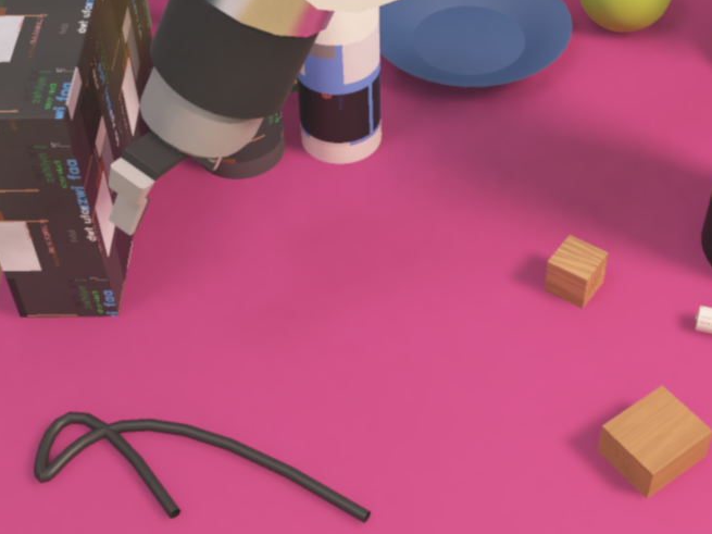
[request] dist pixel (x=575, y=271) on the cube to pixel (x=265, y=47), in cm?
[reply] About 25.4 centimetres.
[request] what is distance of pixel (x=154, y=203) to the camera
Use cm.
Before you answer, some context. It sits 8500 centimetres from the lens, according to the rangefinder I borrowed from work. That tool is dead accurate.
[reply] I think there's been a mix-up: it looks like 78.5 centimetres, not 8500 centimetres.
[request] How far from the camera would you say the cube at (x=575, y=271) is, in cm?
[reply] About 70 centimetres.
